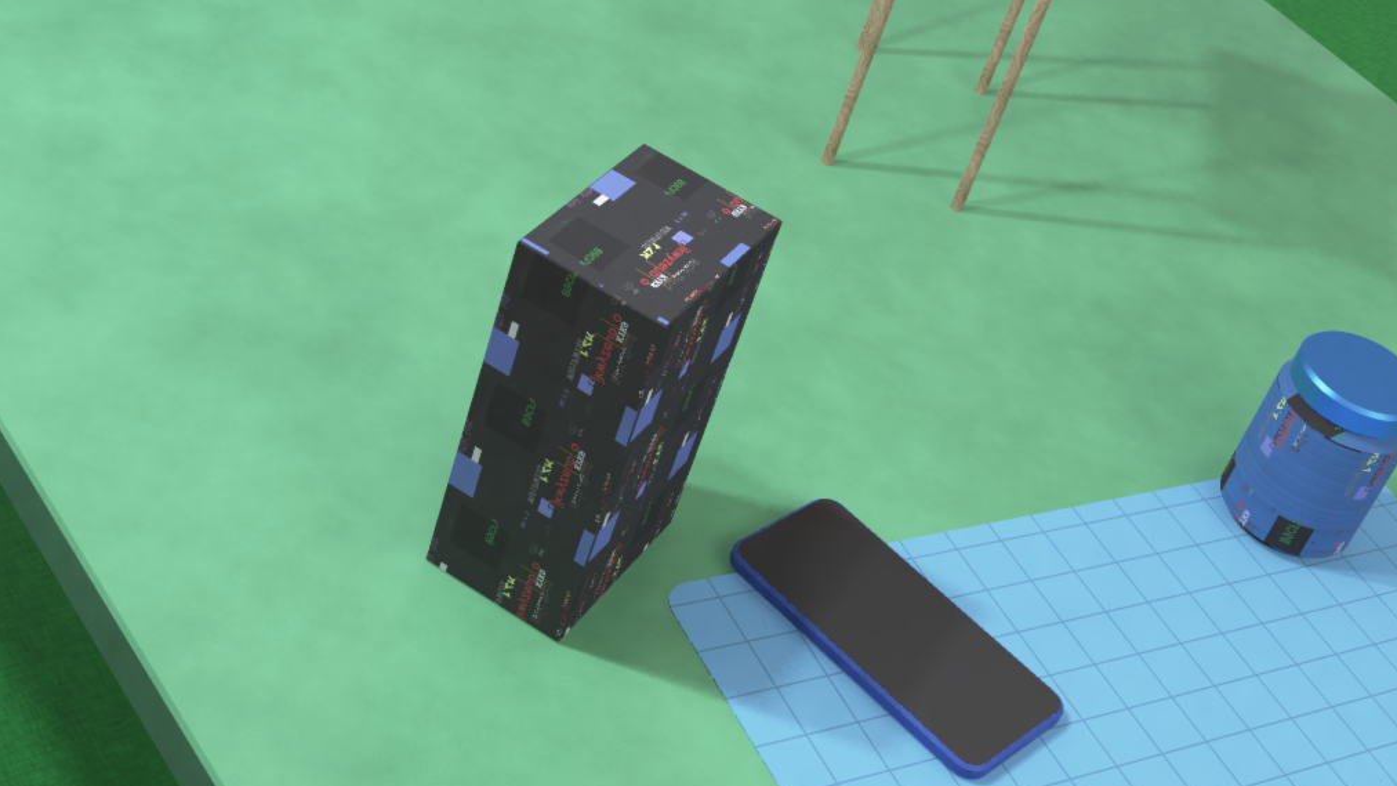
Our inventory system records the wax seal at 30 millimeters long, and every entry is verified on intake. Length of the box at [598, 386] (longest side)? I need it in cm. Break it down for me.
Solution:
Depth ~ 93.0 cm
Edges: (509, 610), (675, 162)
Size in pixels = sqrt((675 - 509)**2 + (610 - 162)**2) = 478 px
Focal length ~ 2280 px
True size = depth * size in pixels / focal length = 93.0 * 478 / 2280 = 19.5 cm
